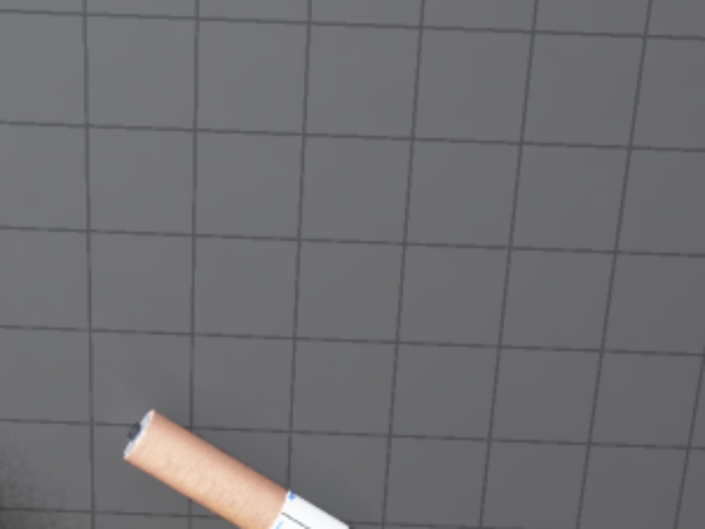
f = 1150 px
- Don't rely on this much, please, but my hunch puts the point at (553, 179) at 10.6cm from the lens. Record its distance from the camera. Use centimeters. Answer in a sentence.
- Measured from the camera, the point at (553, 179) is 20.5cm away.
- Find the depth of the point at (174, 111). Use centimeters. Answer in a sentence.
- The camera sees the point at (174, 111) at a depth of 19.8cm.
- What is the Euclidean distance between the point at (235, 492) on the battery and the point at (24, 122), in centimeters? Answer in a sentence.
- The vector from the point at (235, 492) on the battery to the point at (24, 122) has a length of 7.6cm.
